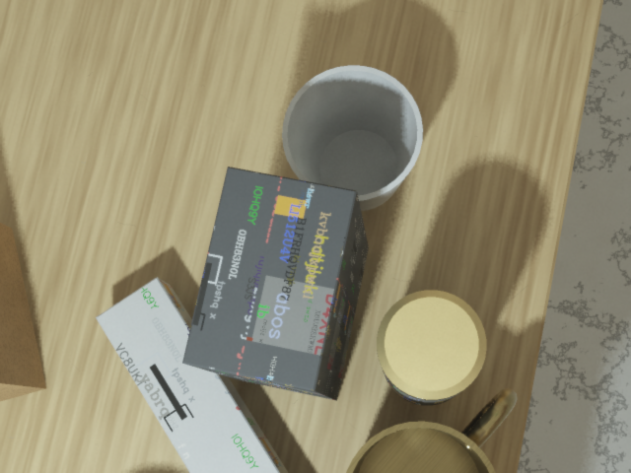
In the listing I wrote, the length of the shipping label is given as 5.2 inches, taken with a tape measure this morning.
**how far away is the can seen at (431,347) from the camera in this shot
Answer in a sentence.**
It's 20 inches away.

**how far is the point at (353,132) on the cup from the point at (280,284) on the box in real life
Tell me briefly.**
approx 7.8 inches

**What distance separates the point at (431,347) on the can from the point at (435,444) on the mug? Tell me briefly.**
Around 5.5 inches.

